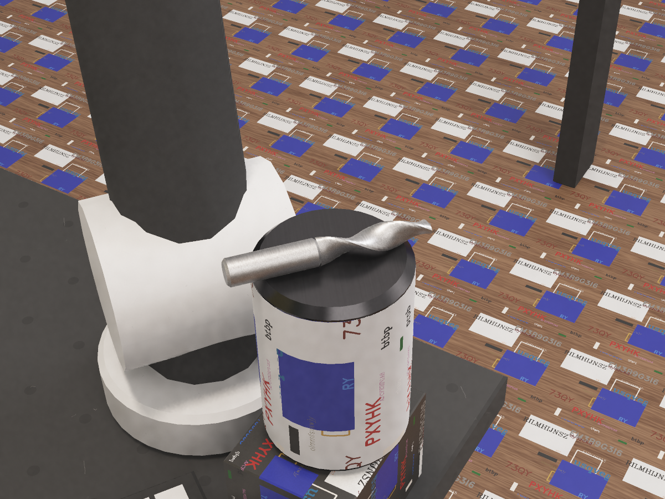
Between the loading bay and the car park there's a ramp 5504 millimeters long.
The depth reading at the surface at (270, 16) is 2478 millimeters.
